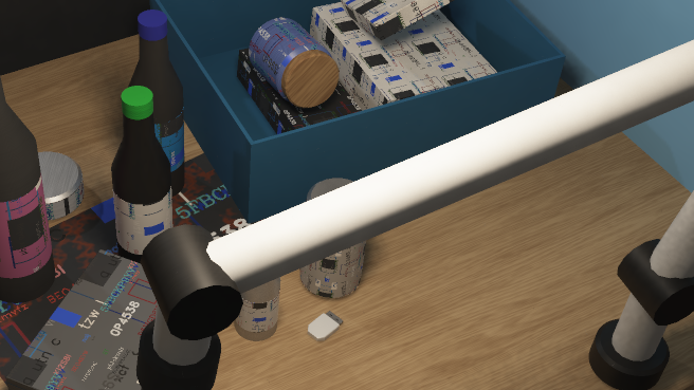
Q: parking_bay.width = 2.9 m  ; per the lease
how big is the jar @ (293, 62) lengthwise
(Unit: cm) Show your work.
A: Distance: about 133.1 cm
Endpoints: (259, 28), (328, 98)
Size in pixels = sqrt((328 - 259)^2 + (98 - 28)^2) = 98 px
Focal length: about 1140 px
True size = distance * size in pixels / focal length = 133.1 * 98 / 1140 = 11.4 cm
